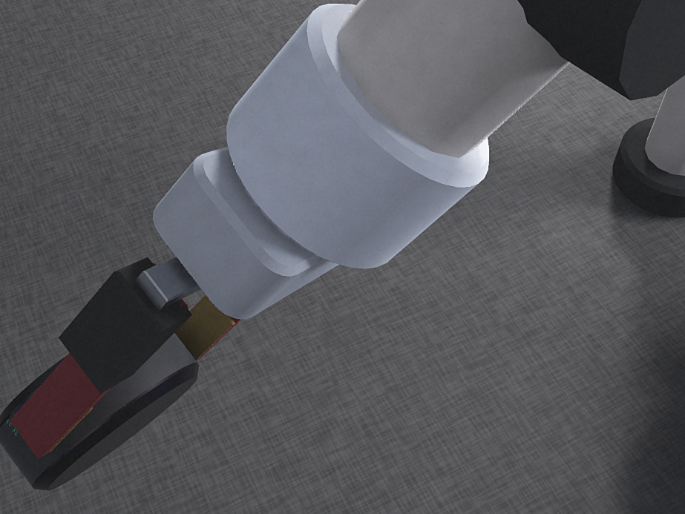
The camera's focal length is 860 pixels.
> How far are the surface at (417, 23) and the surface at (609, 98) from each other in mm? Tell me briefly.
About 653 millimeters apart.
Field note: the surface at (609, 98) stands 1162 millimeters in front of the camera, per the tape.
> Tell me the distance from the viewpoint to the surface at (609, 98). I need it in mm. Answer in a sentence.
The answer is 1162 millimeters.
